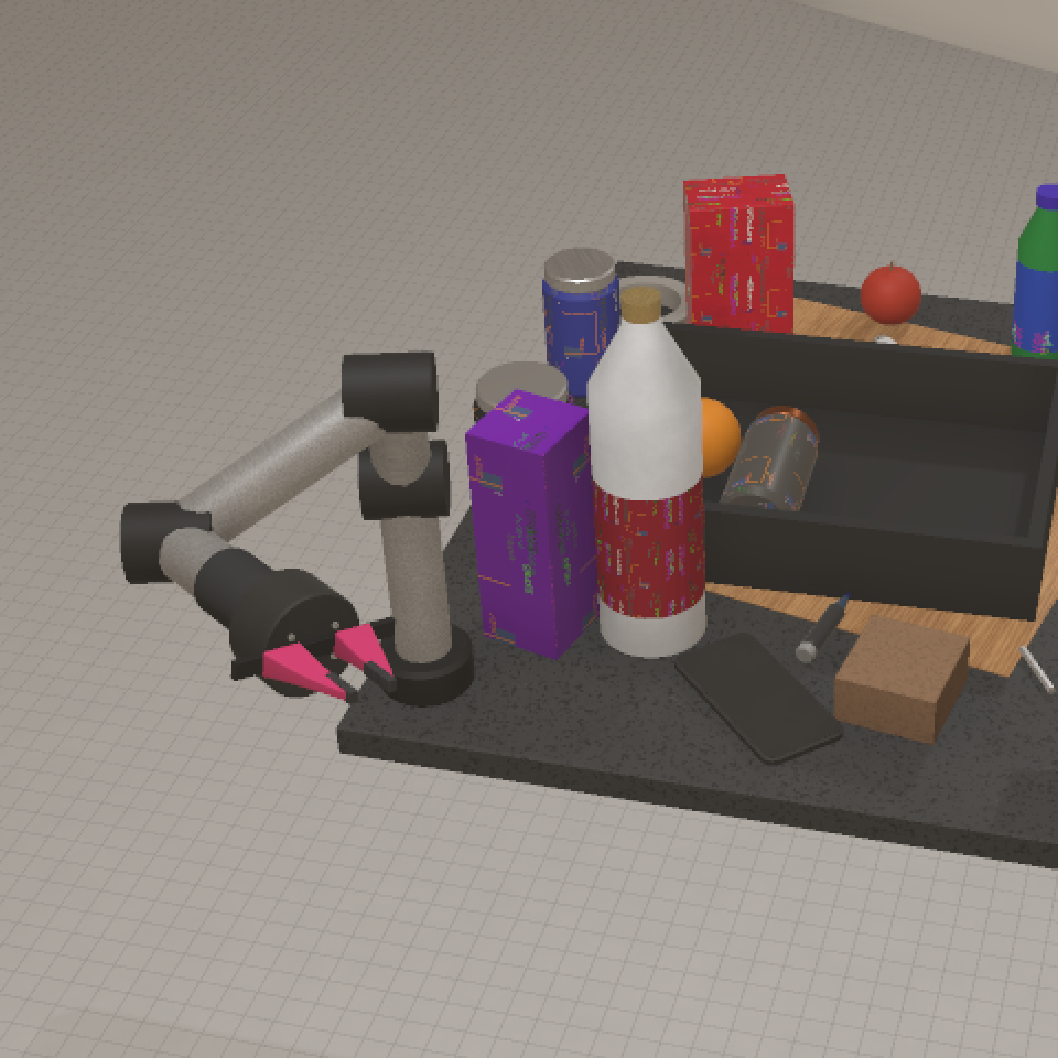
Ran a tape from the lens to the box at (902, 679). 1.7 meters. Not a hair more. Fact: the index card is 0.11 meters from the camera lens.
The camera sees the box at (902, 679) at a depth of 1.7 meters.
